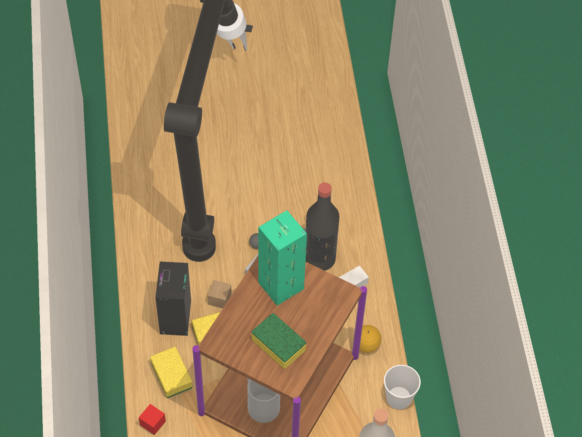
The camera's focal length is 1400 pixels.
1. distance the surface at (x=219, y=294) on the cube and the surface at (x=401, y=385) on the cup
0.47 m
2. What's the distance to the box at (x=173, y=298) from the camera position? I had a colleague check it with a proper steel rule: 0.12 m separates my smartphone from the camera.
3.11 m
